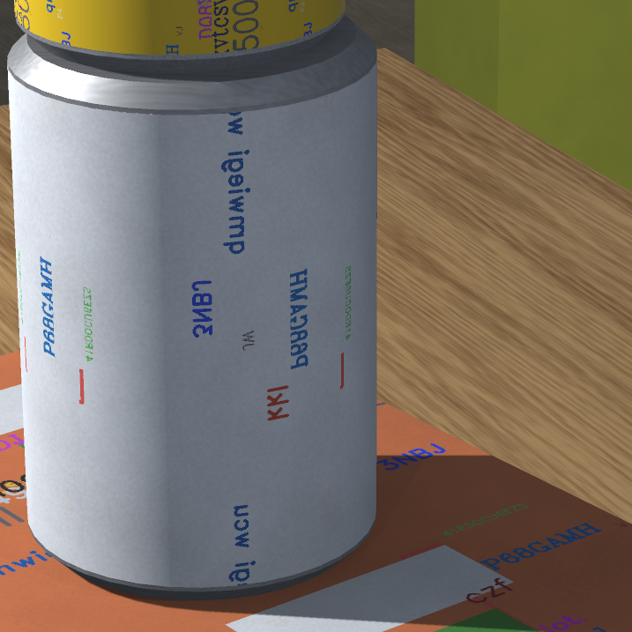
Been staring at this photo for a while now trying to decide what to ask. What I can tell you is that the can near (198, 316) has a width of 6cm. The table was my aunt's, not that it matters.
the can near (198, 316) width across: 6cm.
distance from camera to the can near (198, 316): 49cm.
